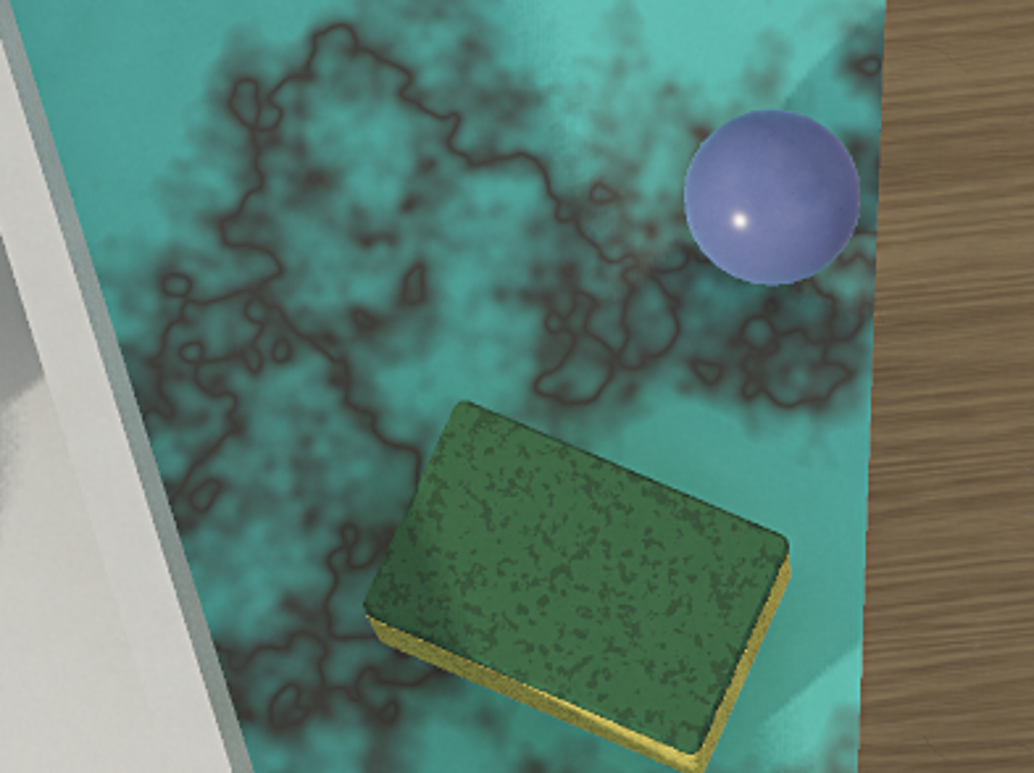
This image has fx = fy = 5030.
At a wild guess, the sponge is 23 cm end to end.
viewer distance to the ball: 120 cm
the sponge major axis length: 9 cm
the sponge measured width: 6 cm
